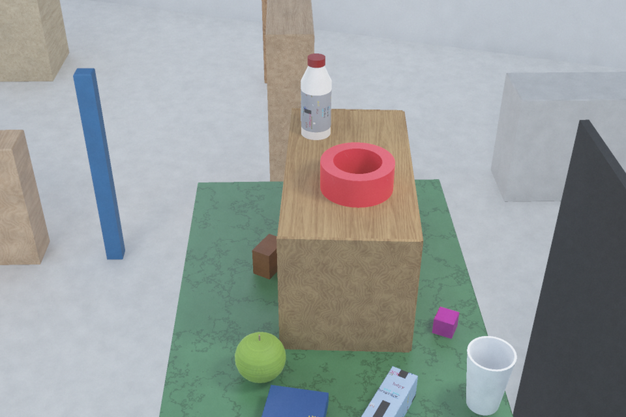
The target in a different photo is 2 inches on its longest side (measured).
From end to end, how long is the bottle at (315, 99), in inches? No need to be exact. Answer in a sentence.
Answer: It measures roughly 6 inches.
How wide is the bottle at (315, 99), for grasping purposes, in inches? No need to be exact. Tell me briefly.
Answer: The bottle at (315, 99): about 2 inches.
